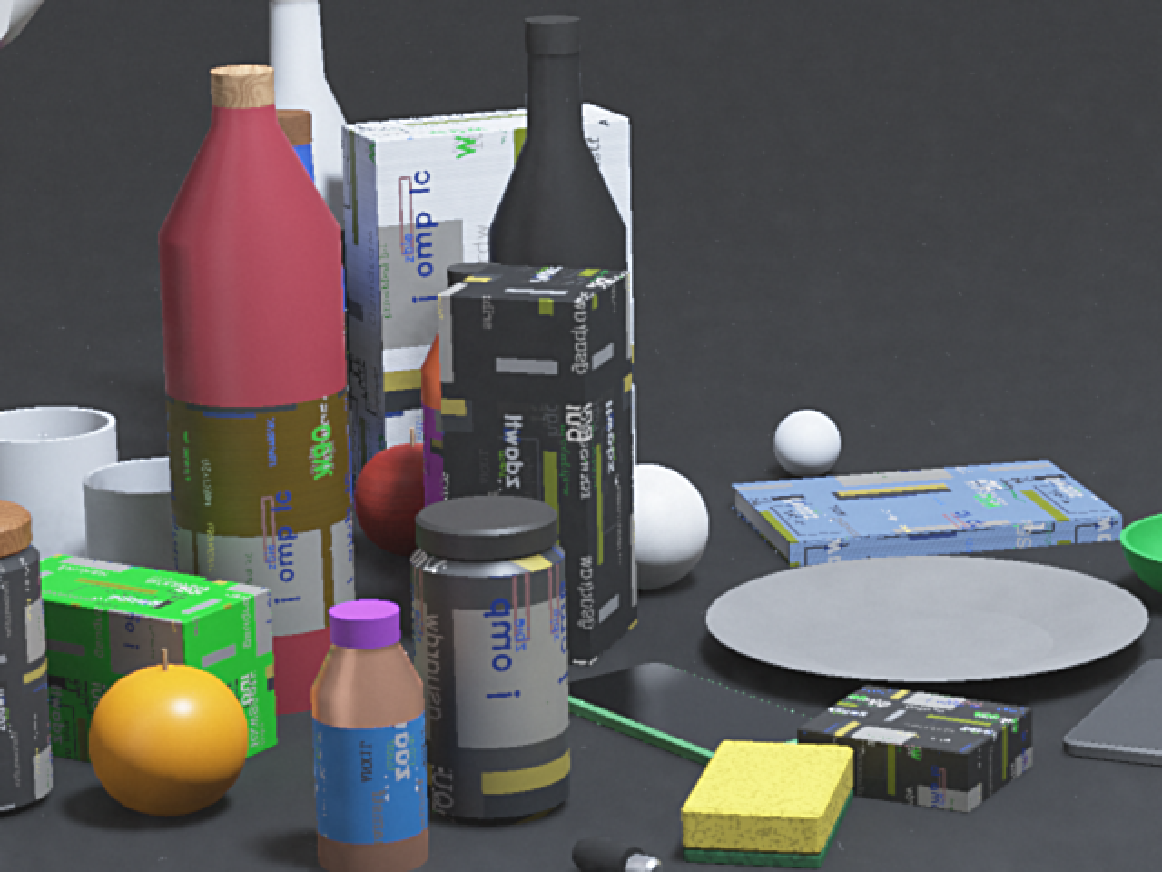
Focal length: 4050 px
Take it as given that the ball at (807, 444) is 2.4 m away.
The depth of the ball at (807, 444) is 2.4 m.
